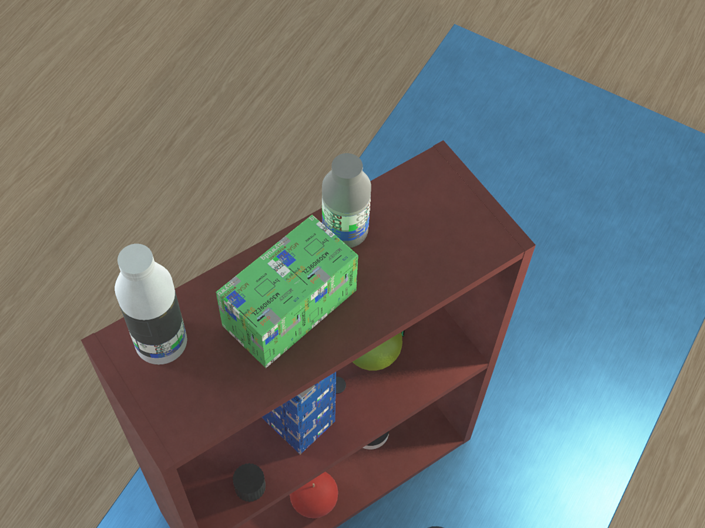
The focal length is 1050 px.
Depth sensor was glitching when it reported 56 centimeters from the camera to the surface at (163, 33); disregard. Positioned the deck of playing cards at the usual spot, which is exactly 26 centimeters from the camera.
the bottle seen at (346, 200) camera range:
102.7 centimeters.
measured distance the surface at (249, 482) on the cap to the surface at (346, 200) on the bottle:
39.5 centimeters.
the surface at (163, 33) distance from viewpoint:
289 centimeters.
